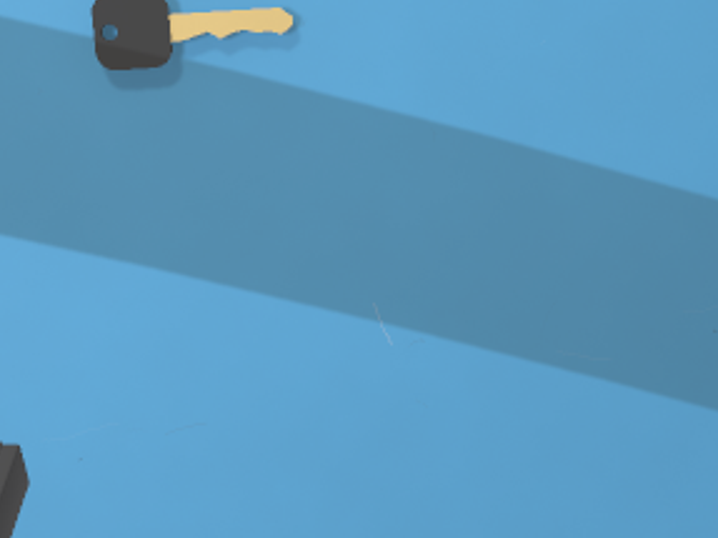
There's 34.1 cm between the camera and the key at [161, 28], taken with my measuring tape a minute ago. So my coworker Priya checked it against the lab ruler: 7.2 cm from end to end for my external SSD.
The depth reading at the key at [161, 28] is 34.1 cm.
